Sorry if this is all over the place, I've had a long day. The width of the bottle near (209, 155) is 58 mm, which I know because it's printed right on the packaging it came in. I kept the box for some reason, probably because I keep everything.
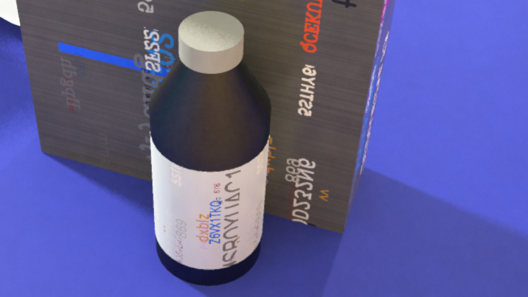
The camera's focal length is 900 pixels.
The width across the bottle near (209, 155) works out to 58 mm.
